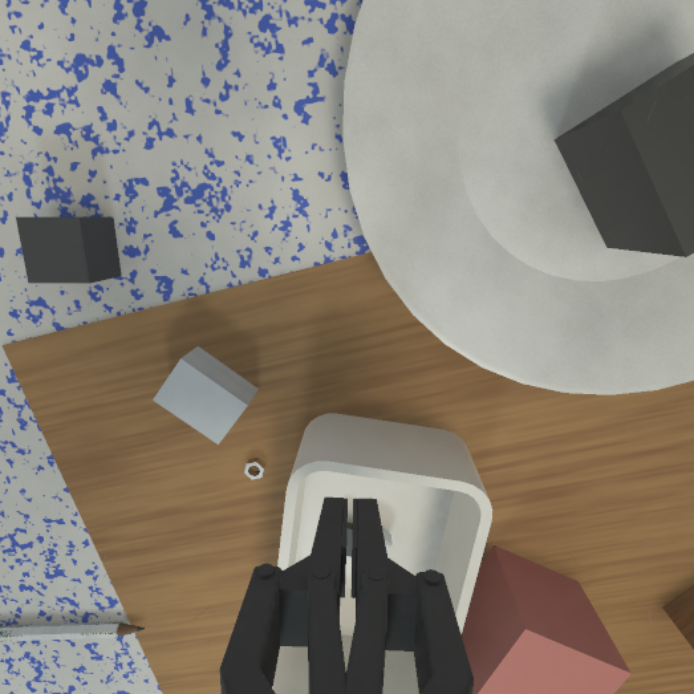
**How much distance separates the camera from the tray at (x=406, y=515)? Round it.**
10 in

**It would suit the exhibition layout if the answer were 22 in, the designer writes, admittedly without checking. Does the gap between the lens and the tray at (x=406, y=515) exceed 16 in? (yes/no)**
no

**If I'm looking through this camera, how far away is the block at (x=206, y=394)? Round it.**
8 in

